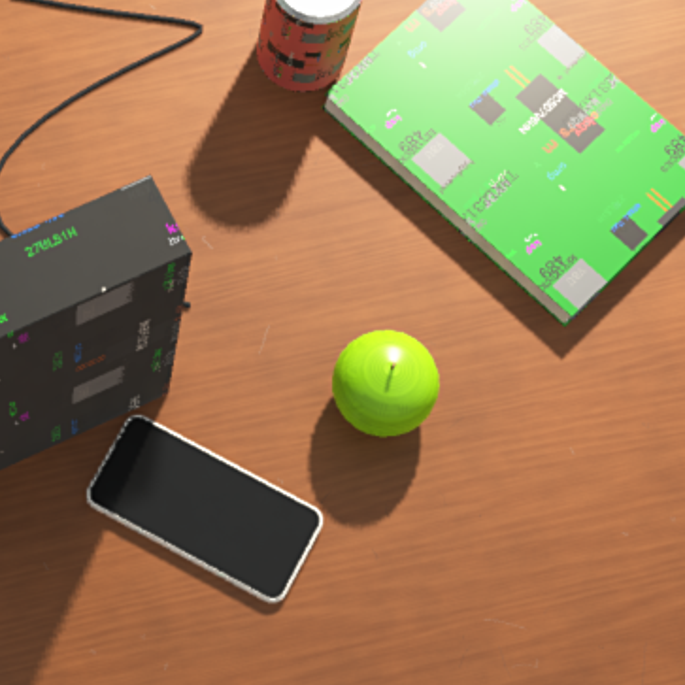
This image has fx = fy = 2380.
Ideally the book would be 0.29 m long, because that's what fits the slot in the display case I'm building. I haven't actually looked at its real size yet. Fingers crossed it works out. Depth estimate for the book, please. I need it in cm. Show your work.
Physical size: about 23.7 cm
Edge pixels: (399, 27), (644, 248)
Size in the image = sqrt((644 - 399)^2 + (248 - 27)^2) = 330 px
Distance = focal length * physical size / size in the image = 2380 * 23.7 / 330 = 170.9 cm
